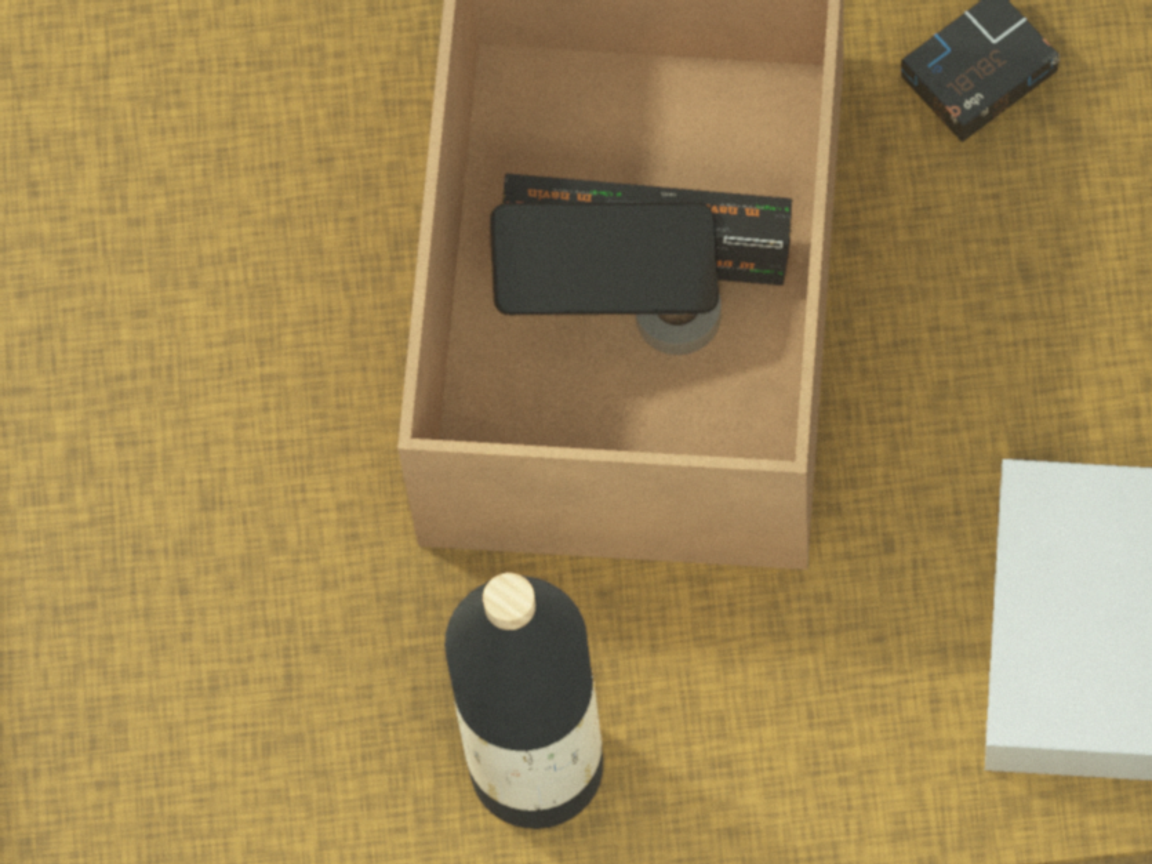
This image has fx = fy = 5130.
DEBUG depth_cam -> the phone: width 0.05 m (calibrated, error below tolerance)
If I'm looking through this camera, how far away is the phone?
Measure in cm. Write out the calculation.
True size ≈ 5.0 cm (from the question)
Opposite edges: (604, 203), (604, 313)
Size in the image = 313 - 203 = 110 px
Distance from the camera = focal length * true size / size in the image = 5130 * 5.0 / 110 = 233.2 cm
